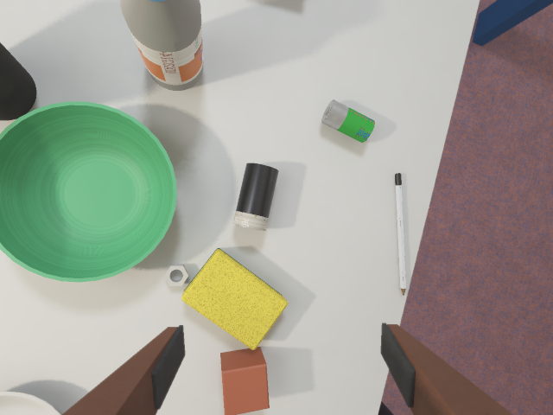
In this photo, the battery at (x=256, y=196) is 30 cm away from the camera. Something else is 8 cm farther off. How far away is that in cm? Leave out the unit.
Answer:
38
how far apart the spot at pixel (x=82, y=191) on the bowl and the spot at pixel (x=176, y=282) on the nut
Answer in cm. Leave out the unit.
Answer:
12.2
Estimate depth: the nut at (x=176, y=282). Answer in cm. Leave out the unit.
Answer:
30.6
